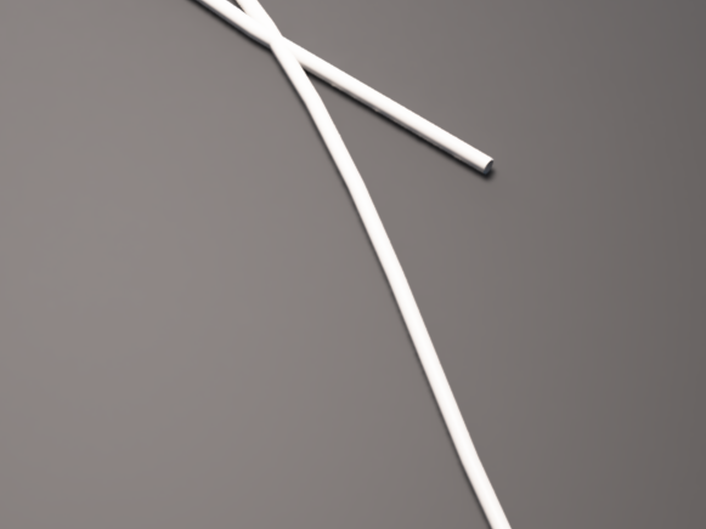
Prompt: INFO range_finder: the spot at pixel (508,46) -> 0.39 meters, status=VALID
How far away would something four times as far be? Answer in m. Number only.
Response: 1.56

